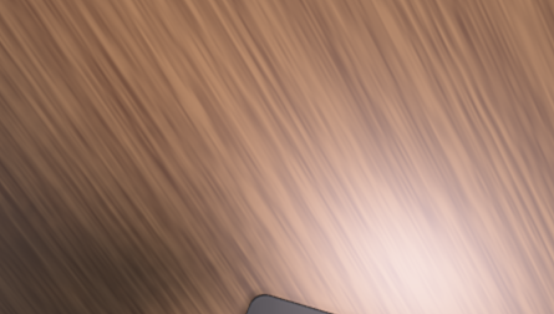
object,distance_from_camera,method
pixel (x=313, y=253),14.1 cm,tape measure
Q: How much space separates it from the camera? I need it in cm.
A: That's 14.1 cm.
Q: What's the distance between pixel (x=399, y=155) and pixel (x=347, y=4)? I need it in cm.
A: I get 4.3 cm.
